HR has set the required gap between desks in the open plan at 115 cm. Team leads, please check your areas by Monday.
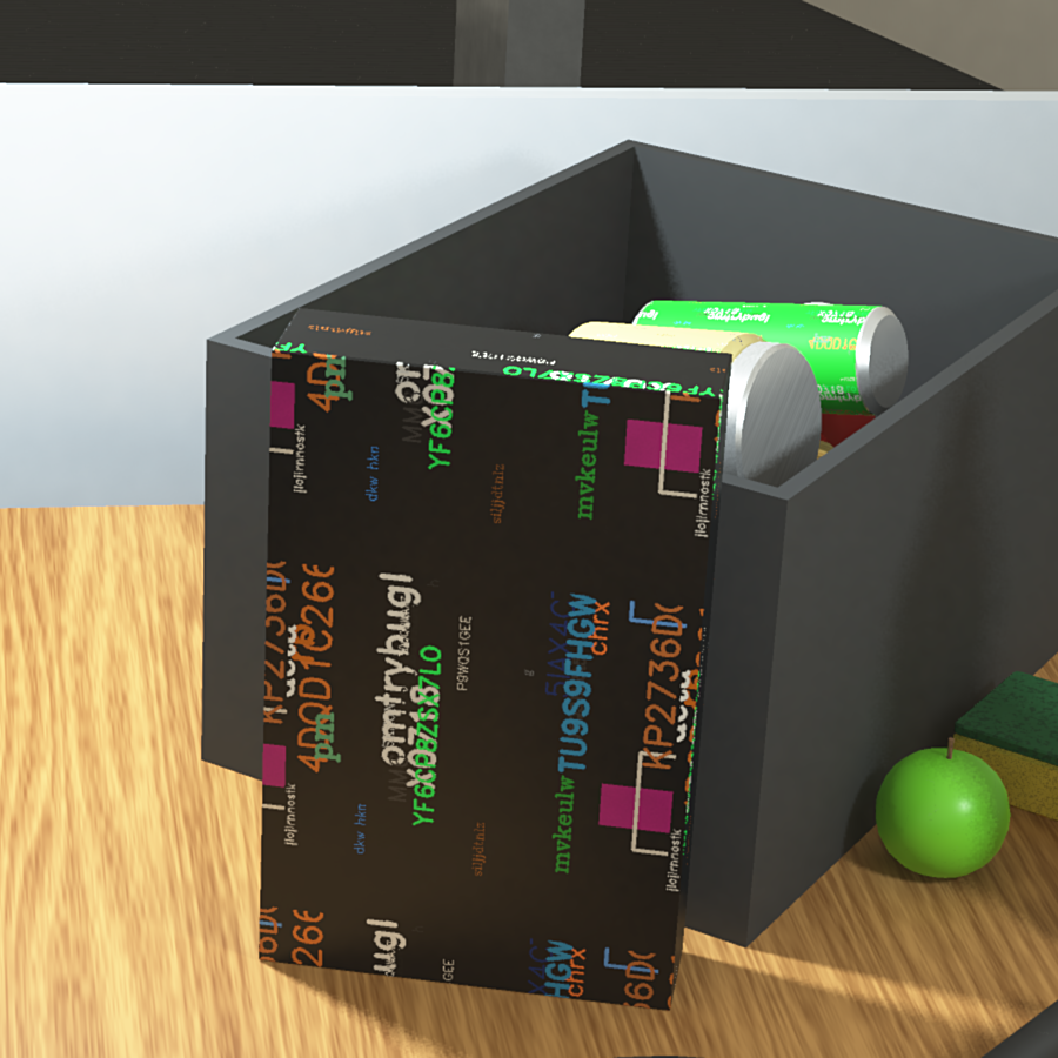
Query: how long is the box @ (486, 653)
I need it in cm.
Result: 29 cm
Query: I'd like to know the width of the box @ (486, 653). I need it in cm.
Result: 18 cm
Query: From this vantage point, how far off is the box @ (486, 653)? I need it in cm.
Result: 134 cm
